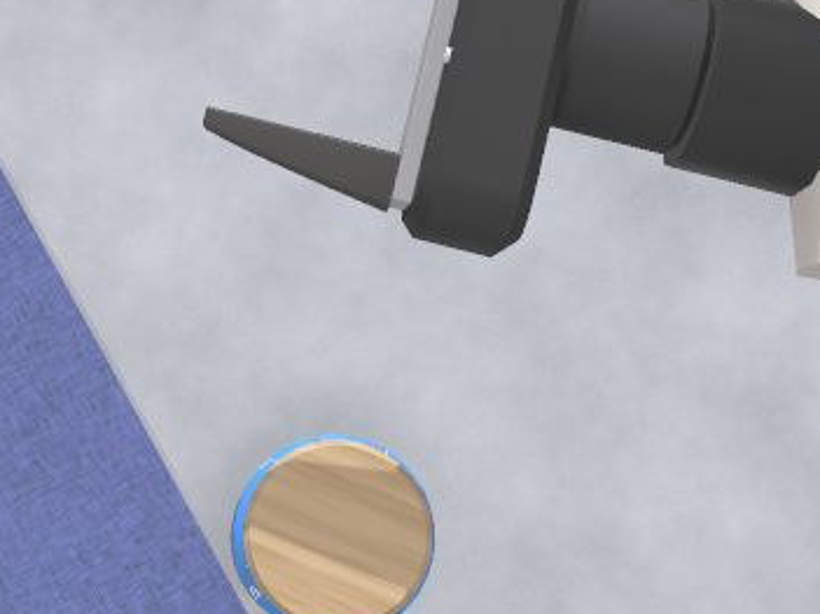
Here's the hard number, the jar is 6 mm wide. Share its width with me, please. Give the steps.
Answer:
6 mm can't be right, so I'll go by the picture.
Depth ≈ 72.4 cm
Edge pixels: (262, 465), (404, 607)
Apparent size = √((404 - 262)² + (607 - 465)²) = 201 px
Focal length ≈ 2280 px
True size = depth × apparent size / focal length = 72.4 × 201 / 2280 = 6.4 cm
